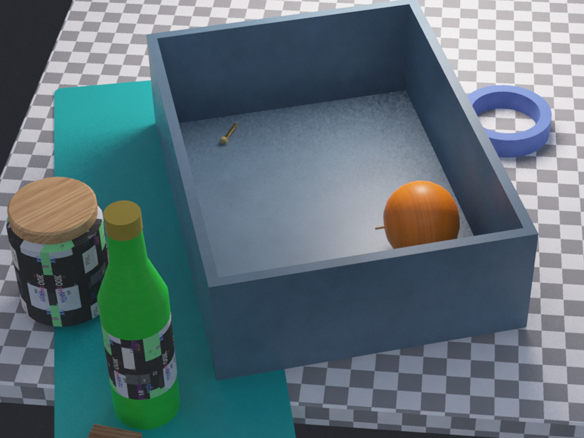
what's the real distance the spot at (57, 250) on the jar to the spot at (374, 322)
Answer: 0.297 meters
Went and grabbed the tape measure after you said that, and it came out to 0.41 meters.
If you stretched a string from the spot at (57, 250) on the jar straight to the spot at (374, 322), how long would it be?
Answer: 0.41 meters
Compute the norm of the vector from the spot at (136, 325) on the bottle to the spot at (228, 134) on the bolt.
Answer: 0.601 meters
